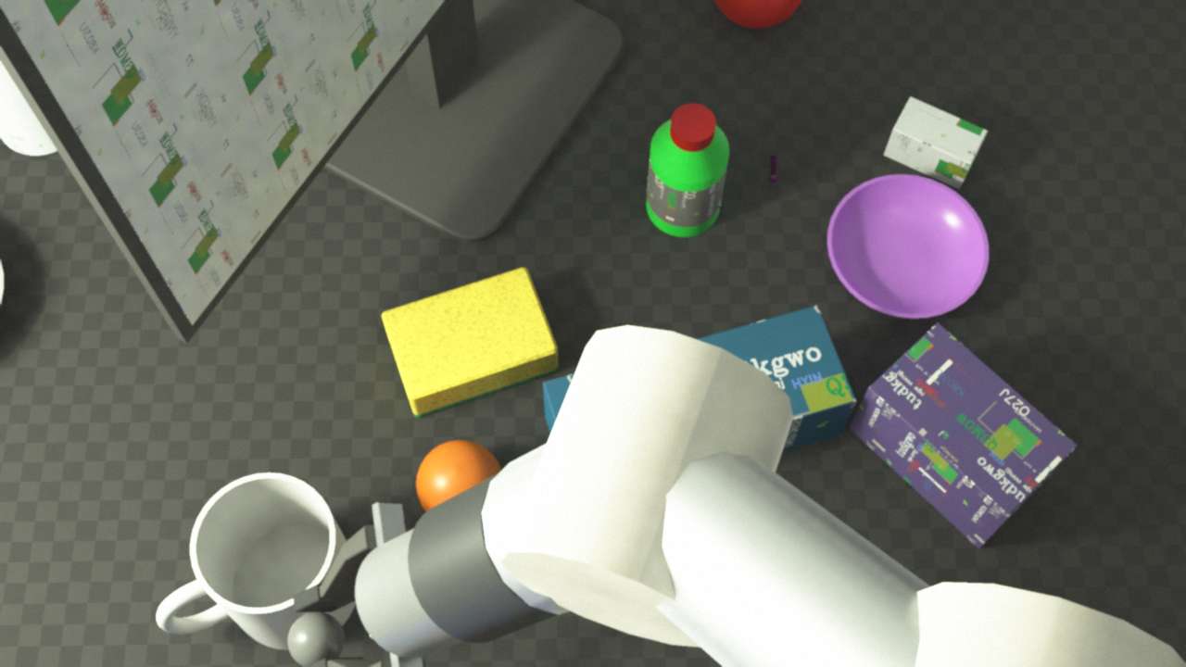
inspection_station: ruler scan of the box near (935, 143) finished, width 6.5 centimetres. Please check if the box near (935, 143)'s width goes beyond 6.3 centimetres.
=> yes
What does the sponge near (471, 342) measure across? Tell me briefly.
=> The width across the sponge near (471, 342) works out to 11.2 centimetres.
